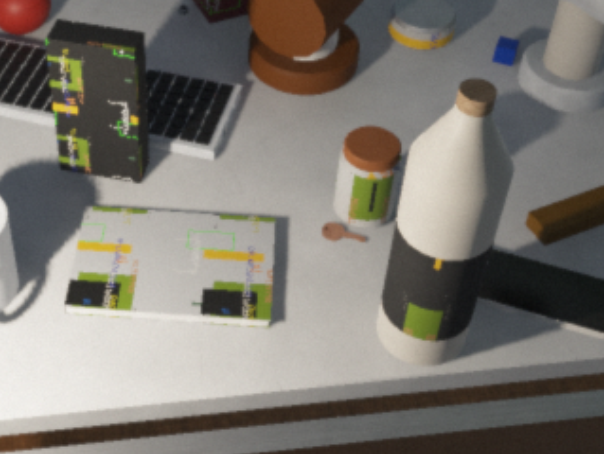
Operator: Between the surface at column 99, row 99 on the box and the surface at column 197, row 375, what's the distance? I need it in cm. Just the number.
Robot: 31.5
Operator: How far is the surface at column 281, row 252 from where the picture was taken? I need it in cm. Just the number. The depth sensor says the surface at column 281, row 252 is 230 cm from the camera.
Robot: 230
